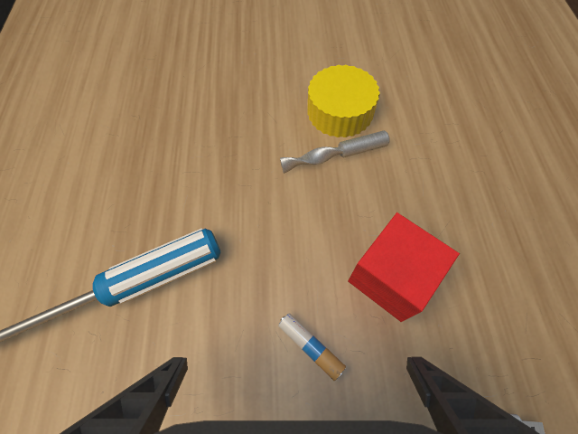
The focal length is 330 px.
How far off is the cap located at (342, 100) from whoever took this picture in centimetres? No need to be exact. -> 25 centimetres
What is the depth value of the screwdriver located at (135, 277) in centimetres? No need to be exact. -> 20 centimetres
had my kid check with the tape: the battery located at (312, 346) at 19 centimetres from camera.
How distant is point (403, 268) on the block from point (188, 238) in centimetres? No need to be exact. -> 13 centimetres
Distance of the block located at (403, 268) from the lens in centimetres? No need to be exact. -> 18 centimetres
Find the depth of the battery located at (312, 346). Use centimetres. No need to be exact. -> 19 centimetres
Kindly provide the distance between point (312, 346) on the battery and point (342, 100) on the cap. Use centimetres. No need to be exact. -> 18 centimetres
